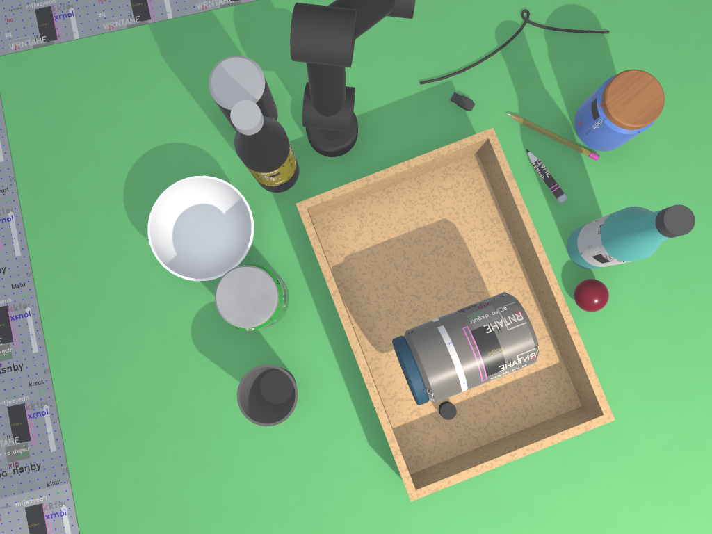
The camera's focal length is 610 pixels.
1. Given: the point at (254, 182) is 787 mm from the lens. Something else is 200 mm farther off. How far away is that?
987 mm
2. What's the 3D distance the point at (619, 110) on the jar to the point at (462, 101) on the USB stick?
189 mm
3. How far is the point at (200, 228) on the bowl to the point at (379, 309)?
249 mm
